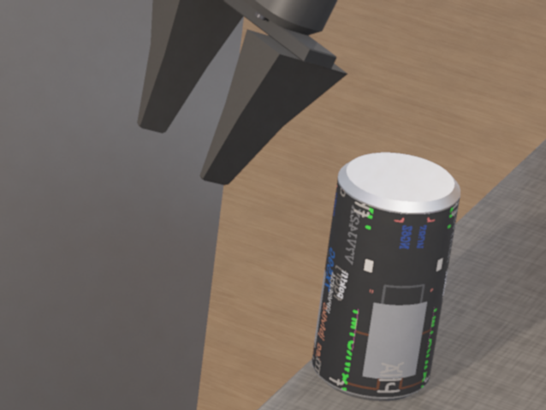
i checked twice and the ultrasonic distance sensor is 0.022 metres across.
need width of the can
0.06 metres
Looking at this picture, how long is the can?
0.13 metres
